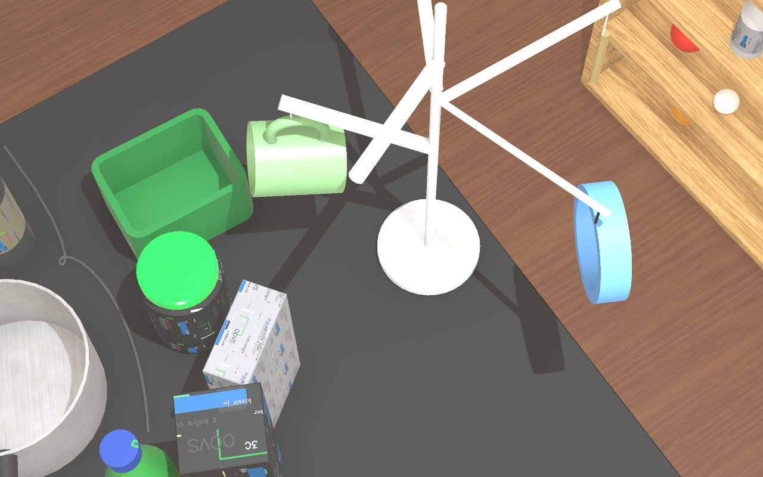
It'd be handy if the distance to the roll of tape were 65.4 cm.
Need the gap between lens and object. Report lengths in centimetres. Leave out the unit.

99.8

